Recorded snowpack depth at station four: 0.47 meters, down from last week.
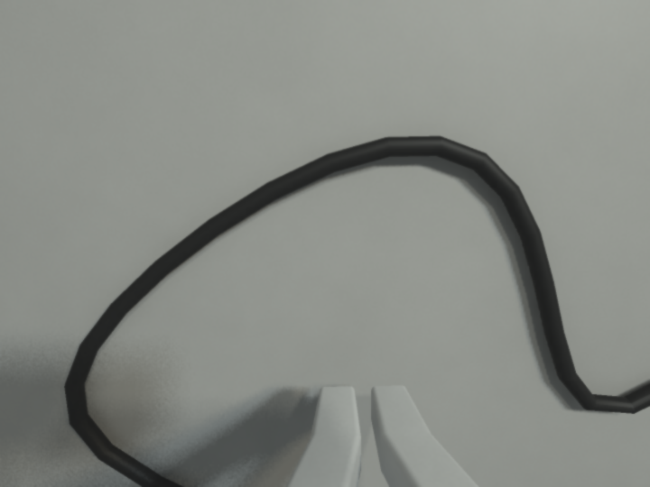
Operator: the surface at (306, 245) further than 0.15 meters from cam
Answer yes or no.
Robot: no
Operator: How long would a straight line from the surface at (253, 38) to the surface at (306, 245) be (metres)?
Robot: My estimate is 0.06 meters.
